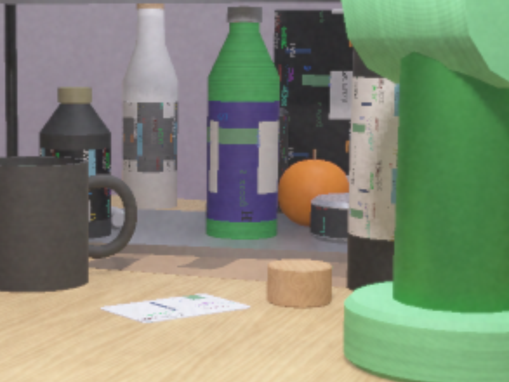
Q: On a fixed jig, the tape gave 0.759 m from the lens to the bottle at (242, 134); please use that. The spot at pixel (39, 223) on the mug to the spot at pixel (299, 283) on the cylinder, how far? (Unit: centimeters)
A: 13.7
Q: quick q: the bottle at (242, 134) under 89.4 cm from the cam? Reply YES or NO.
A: YES.
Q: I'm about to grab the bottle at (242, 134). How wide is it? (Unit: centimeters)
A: 4.5
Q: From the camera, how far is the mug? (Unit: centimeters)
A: 62.3
